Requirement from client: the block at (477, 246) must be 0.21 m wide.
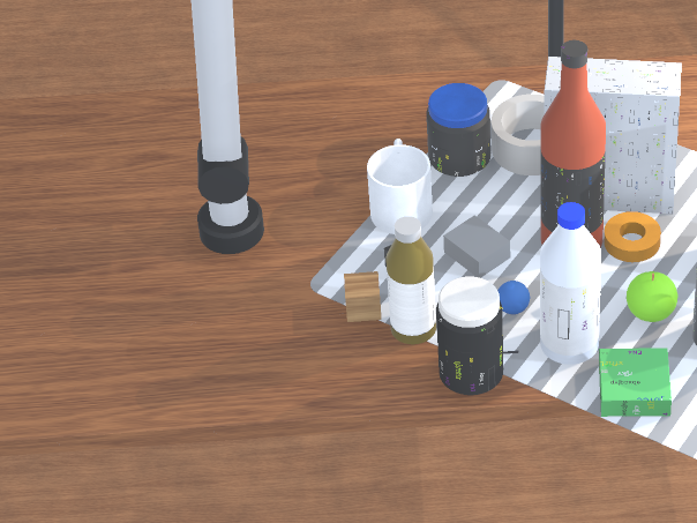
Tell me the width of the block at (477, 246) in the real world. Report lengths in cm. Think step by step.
Depth ≈ 260.7 cm
Edge pixels: (454, 229), (500, 264)
Apparent size = √((500 - 454)² + (264 - 229)²) = 58 px
Focal length ≈ 2160 px
Actual size = depth × apparent size / focal length = 260.7 × 58 / 2160 = 7.0 cm
